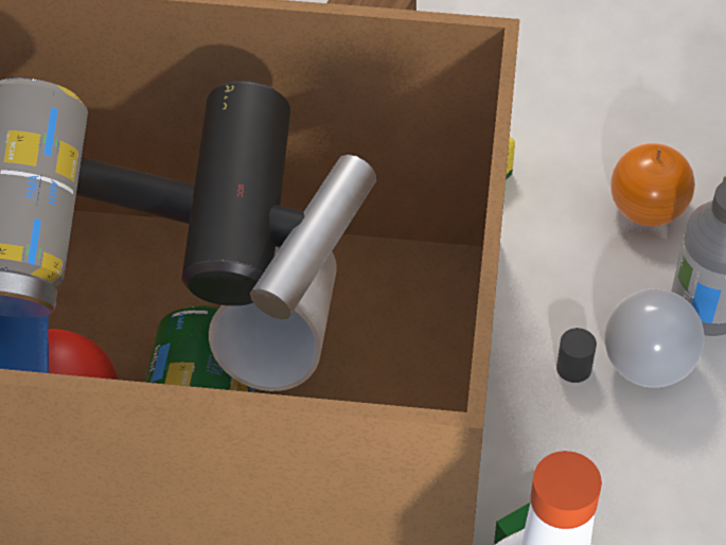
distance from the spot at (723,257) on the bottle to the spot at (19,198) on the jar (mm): 451
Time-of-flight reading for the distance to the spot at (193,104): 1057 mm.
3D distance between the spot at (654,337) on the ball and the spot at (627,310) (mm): 28
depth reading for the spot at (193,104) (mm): 1057
